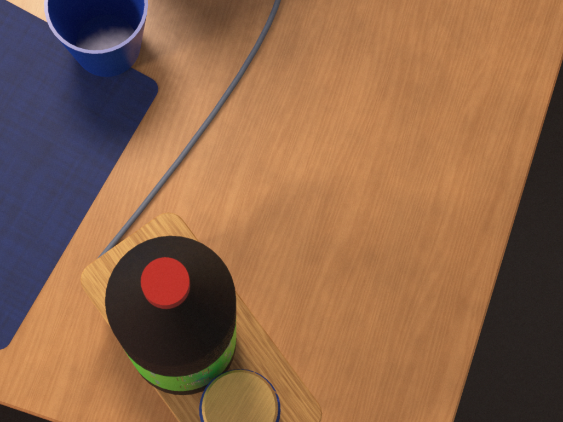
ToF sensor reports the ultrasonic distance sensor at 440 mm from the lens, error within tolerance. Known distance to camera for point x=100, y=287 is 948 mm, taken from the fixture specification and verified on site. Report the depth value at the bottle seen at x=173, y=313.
725 mm
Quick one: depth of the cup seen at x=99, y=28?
1052 mm
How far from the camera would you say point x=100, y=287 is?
948 mm
